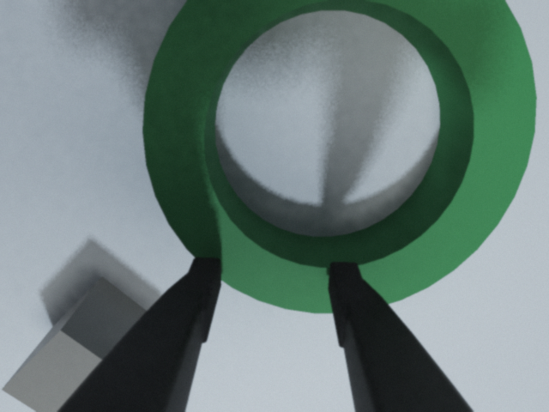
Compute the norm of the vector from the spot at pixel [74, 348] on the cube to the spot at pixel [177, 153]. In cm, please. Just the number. 7
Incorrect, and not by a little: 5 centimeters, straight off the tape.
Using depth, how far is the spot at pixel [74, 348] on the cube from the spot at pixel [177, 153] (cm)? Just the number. 5
